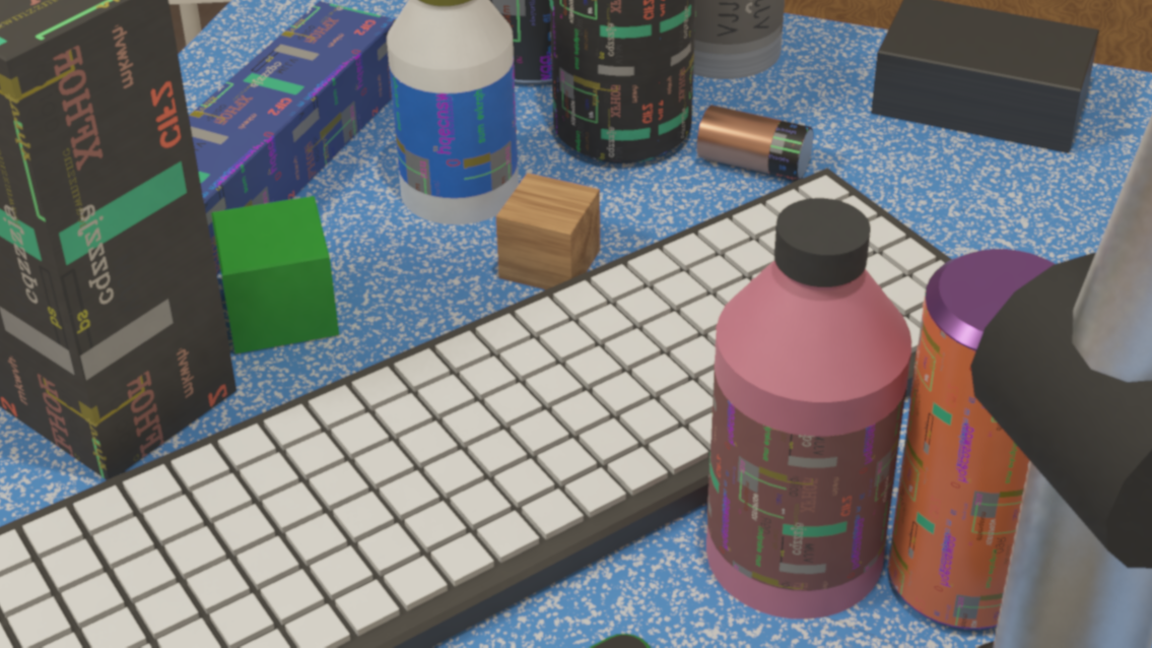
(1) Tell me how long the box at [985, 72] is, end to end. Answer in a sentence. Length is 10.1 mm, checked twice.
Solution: About 10.1 centimeters, going by the photo. Is 10.1 mm a typo?
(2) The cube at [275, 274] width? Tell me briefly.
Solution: Around 4.3 centimeters, I'd say.
